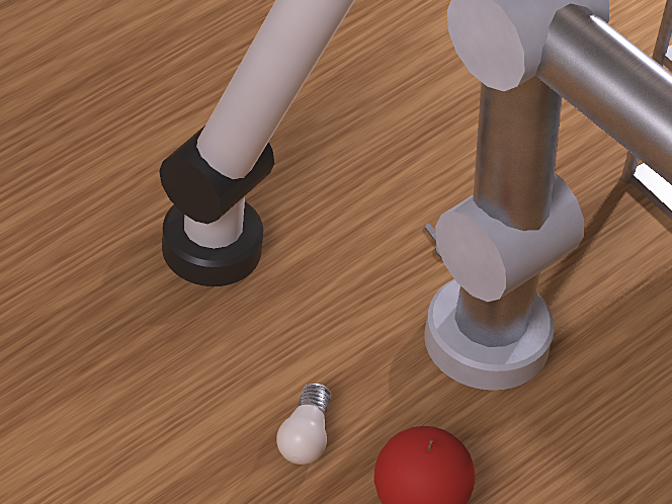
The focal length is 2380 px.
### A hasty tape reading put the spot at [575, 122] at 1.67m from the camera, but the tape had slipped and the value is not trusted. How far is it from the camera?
2.33m.

